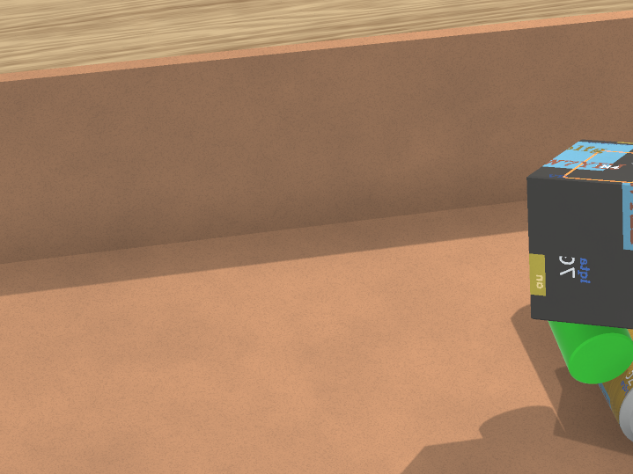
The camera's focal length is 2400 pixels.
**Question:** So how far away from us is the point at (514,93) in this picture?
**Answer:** ~1.322 m.

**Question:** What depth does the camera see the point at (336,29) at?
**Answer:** ~3.162 m.

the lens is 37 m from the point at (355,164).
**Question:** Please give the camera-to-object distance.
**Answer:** 37 m can't be right. It looks like about 1.325 m.

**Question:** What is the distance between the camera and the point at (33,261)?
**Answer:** ~1.31 m.

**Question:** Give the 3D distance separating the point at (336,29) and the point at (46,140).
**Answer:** ~1.917 m.

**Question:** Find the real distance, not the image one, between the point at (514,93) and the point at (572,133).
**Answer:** ~0.049 m.

